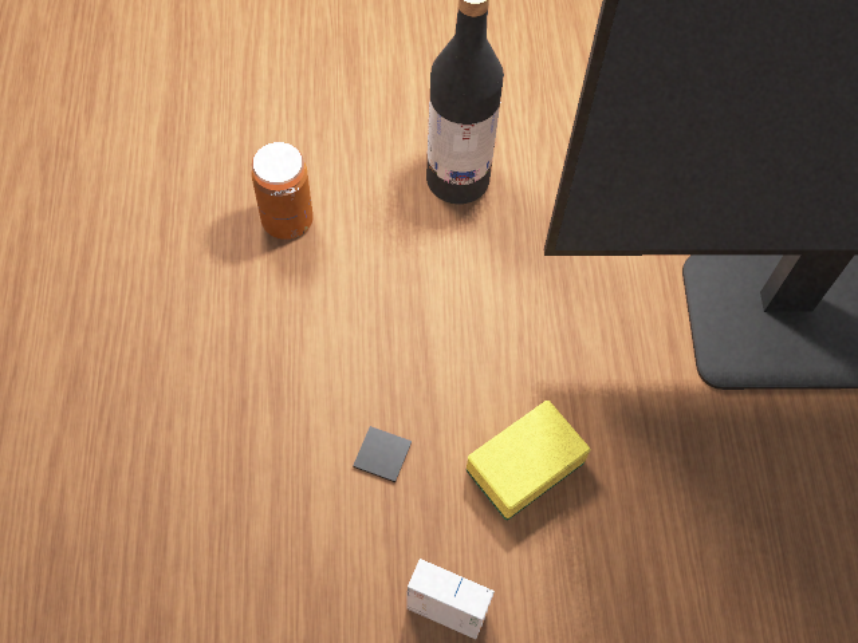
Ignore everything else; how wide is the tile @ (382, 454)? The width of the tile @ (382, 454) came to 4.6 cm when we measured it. 4.6 cm
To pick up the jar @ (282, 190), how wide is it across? 5.8 cm
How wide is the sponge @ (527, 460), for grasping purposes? 7.3 cm
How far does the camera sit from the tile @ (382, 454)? The depth is 109.2 cm.
